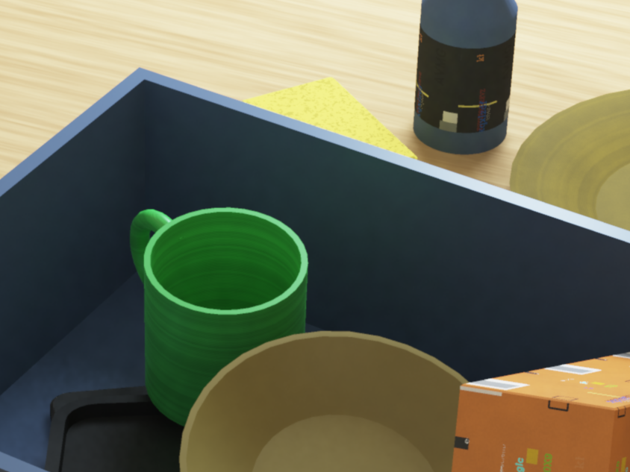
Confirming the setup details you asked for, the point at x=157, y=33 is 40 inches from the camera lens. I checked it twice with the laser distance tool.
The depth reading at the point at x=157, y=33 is 40 inches.
